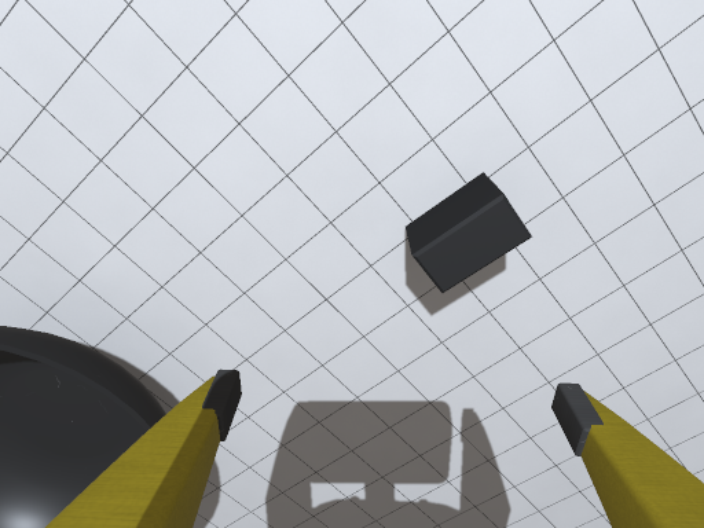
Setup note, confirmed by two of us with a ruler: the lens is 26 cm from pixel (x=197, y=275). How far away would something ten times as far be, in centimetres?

260 cm

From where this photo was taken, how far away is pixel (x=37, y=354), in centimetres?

21.8 cm

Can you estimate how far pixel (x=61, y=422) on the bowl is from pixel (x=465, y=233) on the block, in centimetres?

29 cm

